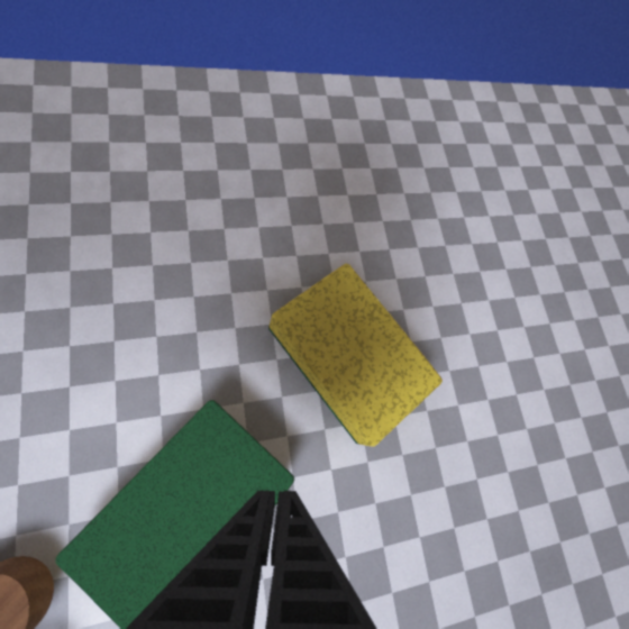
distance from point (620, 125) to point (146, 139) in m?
Approx. 0.493 metres
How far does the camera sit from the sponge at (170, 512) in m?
Approx. 0.195 metres
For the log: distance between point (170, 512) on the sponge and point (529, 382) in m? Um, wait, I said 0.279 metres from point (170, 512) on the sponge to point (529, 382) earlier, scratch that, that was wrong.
Approx. 0.274 metres
